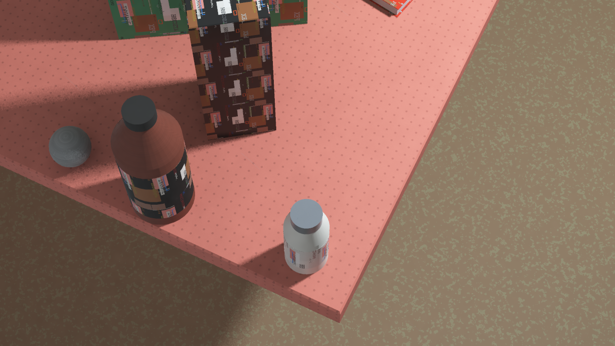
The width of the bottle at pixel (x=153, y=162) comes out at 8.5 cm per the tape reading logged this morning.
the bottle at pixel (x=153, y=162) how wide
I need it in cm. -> 8.5 cm
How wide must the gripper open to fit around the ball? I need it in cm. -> 5.5 cm
